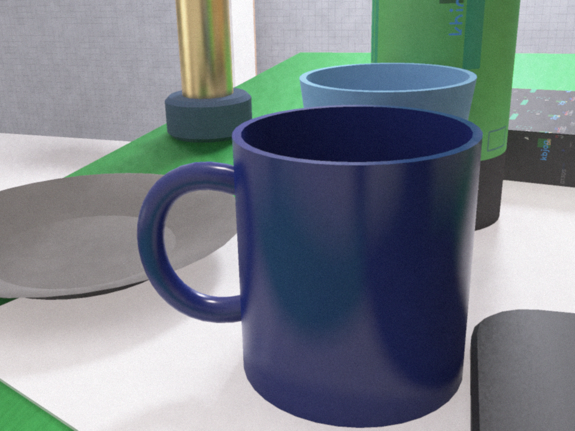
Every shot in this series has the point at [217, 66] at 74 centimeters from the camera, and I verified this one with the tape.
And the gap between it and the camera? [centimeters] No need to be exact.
74 centimeters
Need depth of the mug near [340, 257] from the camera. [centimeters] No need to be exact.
26 centimeters
